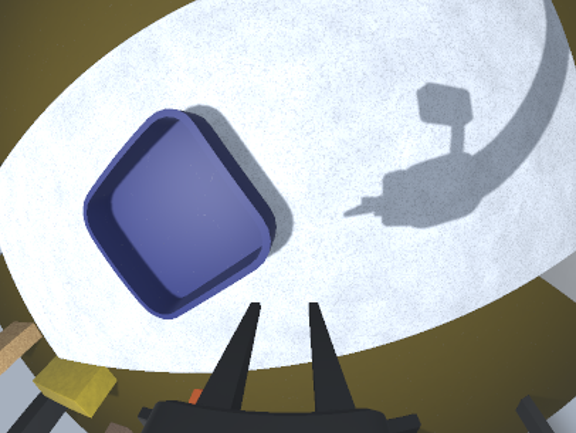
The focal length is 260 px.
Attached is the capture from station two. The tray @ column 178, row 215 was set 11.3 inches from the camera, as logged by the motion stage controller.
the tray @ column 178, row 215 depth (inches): 11.3
